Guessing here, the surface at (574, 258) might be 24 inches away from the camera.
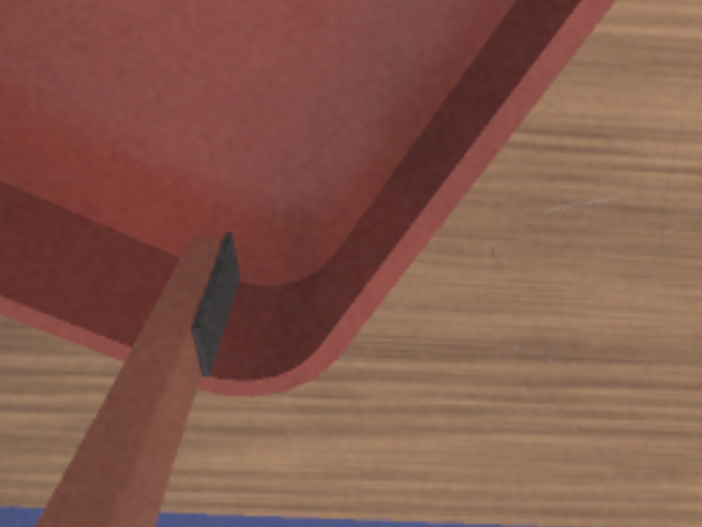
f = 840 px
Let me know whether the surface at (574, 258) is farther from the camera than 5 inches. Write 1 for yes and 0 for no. 1
